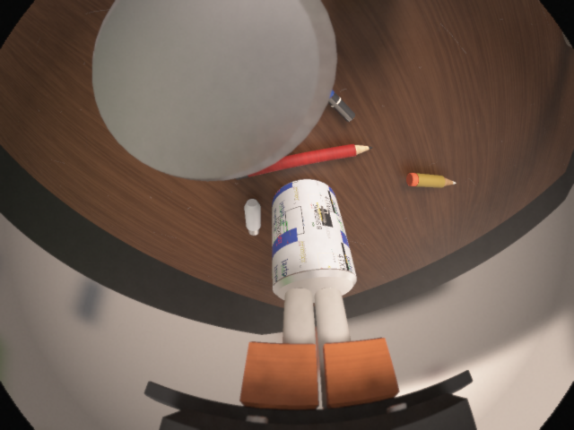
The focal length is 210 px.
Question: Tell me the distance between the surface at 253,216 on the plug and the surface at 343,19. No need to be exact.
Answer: roughly 21 cm

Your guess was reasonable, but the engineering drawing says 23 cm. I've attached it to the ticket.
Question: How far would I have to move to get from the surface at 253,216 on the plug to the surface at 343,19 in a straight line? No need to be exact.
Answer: 23 cm

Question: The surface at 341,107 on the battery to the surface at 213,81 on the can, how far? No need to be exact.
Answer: roughly 16 cm

